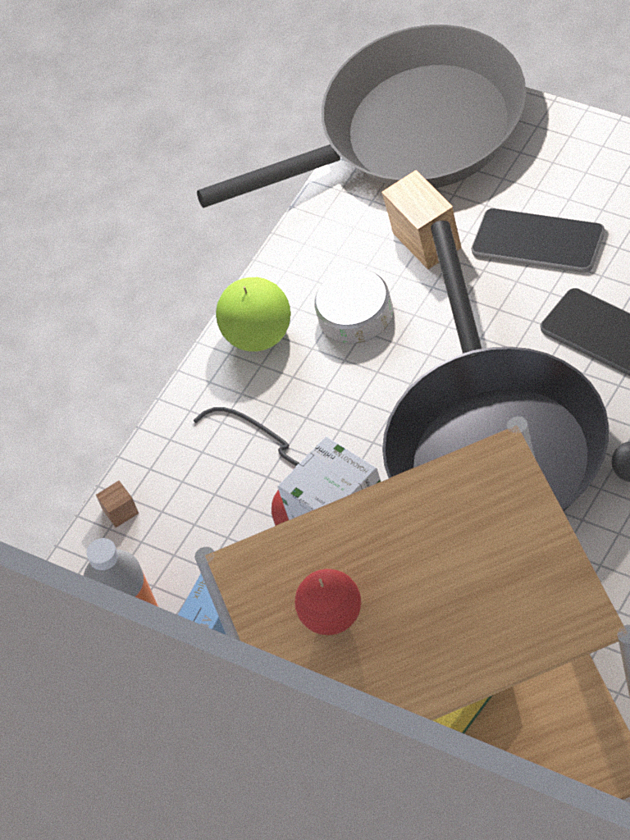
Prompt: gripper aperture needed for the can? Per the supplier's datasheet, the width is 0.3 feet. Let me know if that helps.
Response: 0.3 feet

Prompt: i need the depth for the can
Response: approx. 10.8 feet

